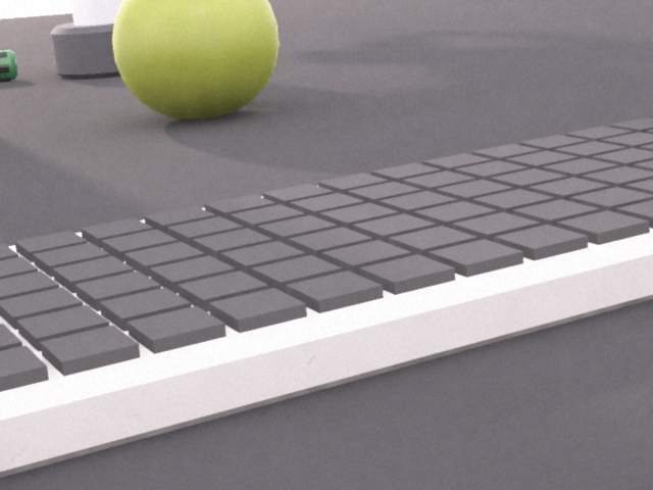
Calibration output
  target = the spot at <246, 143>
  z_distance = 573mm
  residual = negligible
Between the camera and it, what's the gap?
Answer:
The camera is 573mm from the spot at <246, 143>.
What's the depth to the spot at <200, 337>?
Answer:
The camera is 266mm from the spot at <200, 337>.
